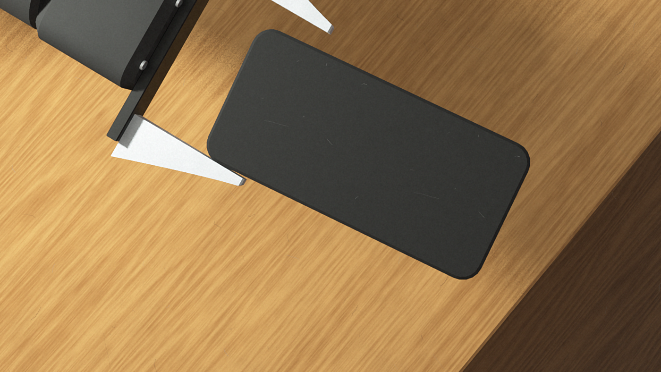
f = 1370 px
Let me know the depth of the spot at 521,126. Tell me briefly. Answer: 980 millimetres from the camera.
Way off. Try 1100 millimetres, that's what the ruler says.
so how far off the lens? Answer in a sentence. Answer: The camera is 1100 millimetres from the spot at 521,126.
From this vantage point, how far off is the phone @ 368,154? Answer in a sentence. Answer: The camera is 720 millimetres from the phone @ 368,154.
